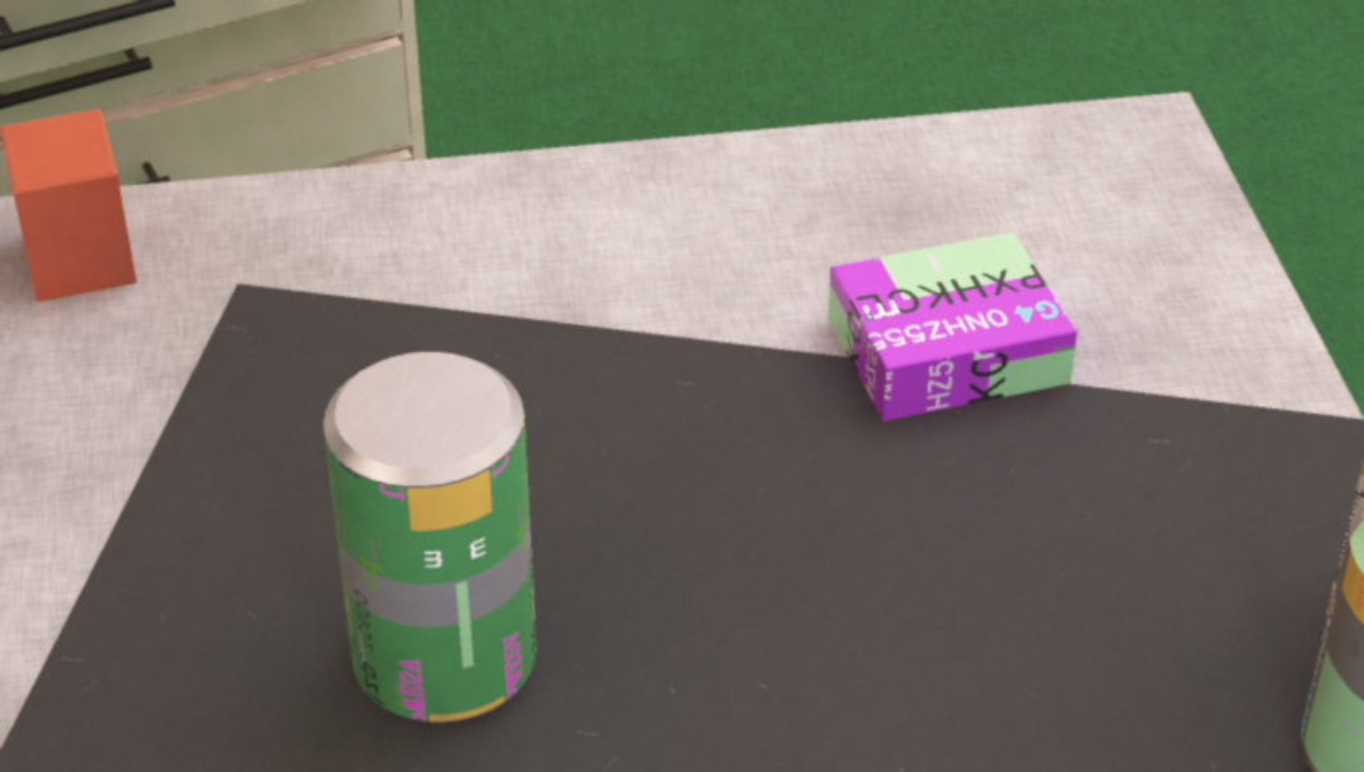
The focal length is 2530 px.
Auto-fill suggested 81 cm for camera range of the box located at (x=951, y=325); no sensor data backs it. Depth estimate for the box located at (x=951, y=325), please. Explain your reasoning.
True size ≈ 8.8 cm
Edge pixels: (842, 346), (1057, 303)
Size in the image = sqrt((1057 - 842)^2 + (346 - 303)^2) = 219 px
Depth = focal length * true size / size in the image = 2530 * 8.8 / 219 = 101.7 cm
